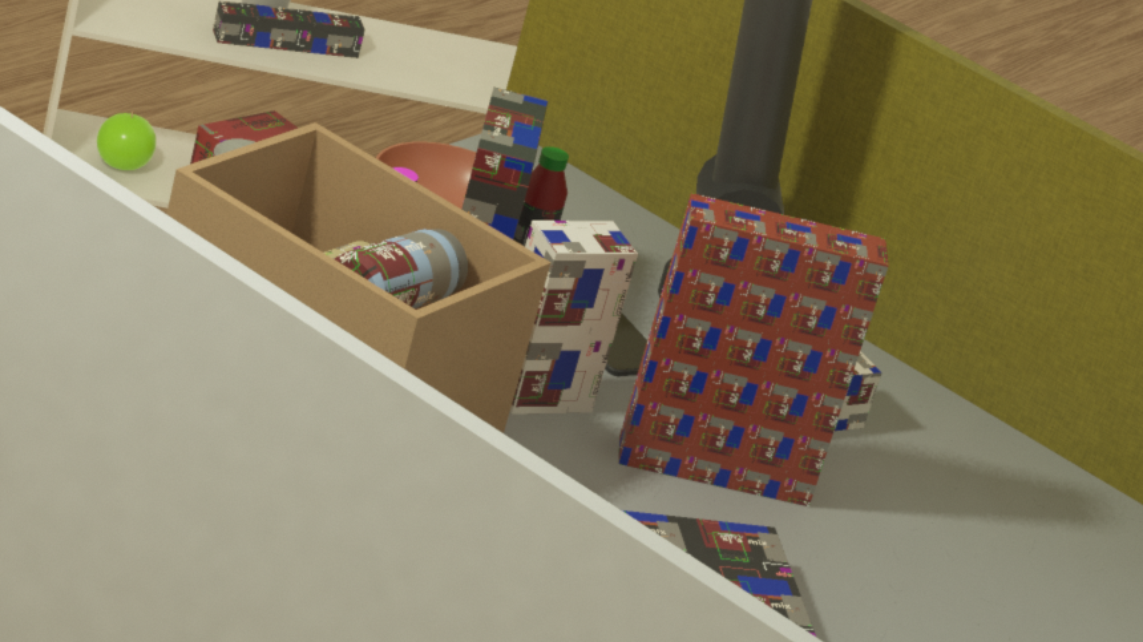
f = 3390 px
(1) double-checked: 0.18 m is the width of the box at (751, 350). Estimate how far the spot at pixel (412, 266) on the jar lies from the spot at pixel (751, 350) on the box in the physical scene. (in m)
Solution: 0.32 m
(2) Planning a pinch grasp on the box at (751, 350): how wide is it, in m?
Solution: 0.18 m
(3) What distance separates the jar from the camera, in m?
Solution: Depth: 2.81 m.
